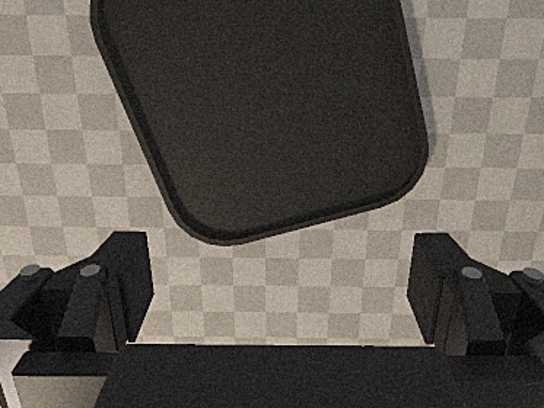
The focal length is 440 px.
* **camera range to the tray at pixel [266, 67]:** 33.8 centimetres
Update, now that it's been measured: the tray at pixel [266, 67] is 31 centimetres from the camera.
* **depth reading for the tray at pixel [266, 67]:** 31 centimetres
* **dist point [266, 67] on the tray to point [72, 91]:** 14.8 centimetres
